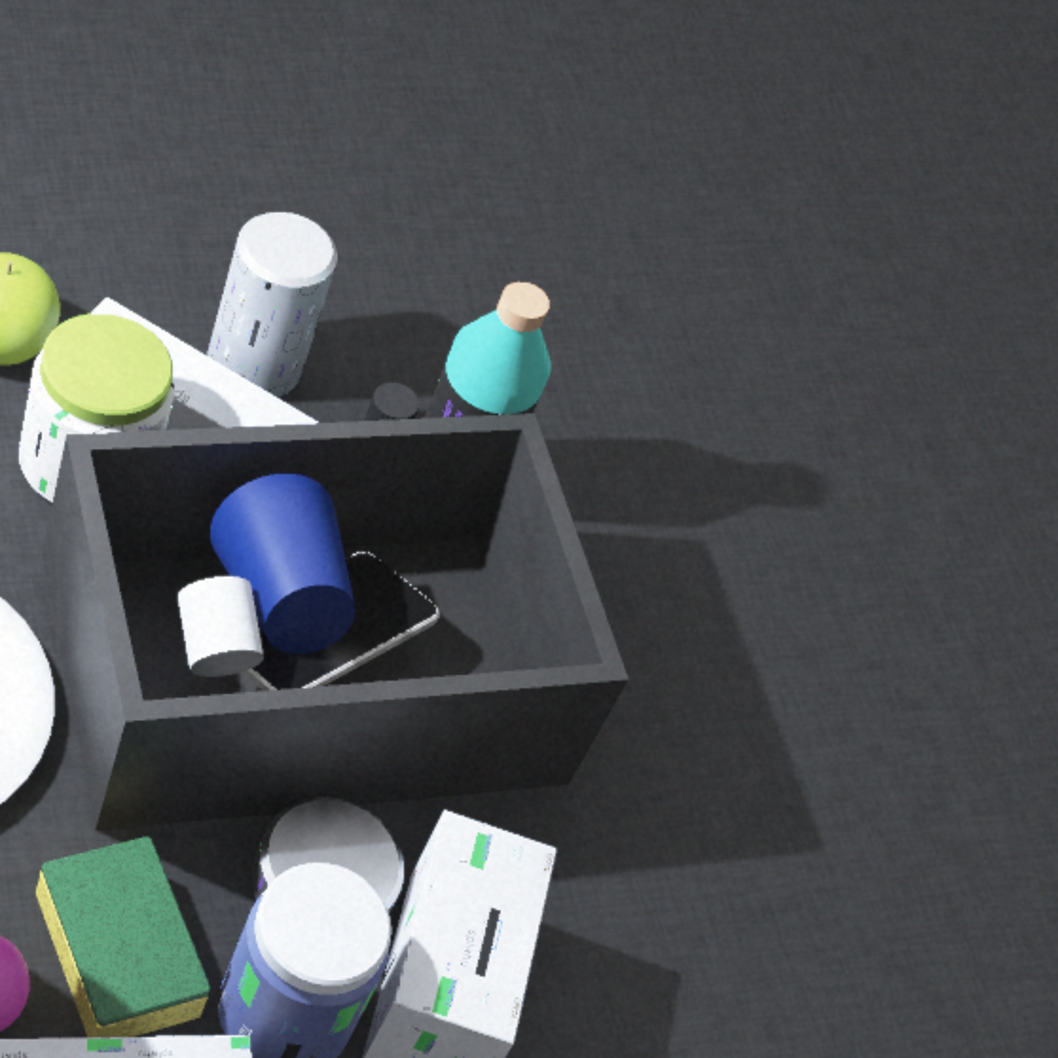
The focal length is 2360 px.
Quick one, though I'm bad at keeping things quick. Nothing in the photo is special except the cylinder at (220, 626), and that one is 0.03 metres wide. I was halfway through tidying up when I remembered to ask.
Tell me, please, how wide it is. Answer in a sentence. The true width of the cylinder at (220, 626) is 0.03 metres.
